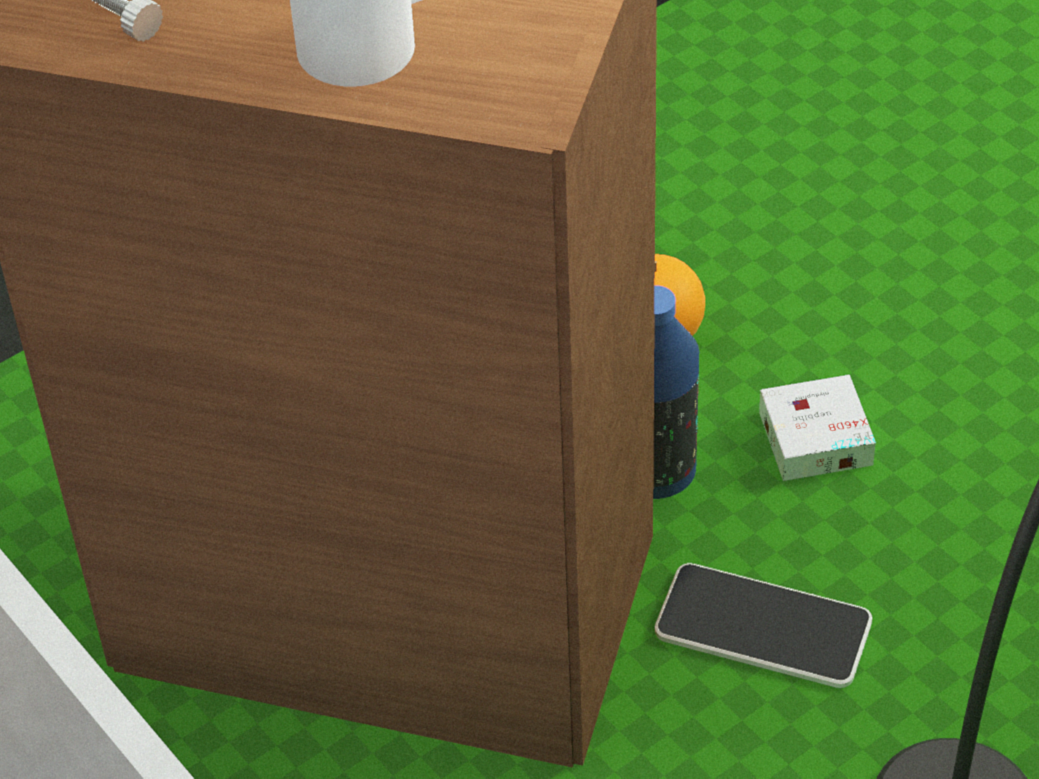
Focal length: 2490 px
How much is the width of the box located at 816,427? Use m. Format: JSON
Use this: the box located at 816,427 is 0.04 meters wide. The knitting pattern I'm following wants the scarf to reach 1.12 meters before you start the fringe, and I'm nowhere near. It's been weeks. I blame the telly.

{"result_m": 0.04}

